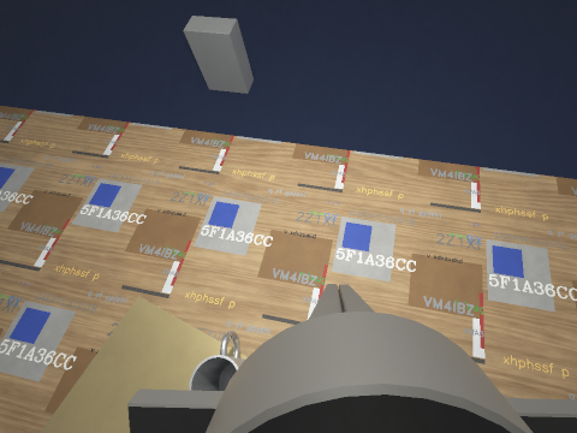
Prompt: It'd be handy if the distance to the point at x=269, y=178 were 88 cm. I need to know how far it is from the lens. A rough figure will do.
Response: ~69 cm

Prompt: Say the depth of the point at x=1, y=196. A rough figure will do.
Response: ~76 cm

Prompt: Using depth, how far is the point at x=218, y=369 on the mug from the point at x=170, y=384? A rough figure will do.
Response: ~9 cm

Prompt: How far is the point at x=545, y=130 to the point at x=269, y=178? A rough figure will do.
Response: ~164 cm

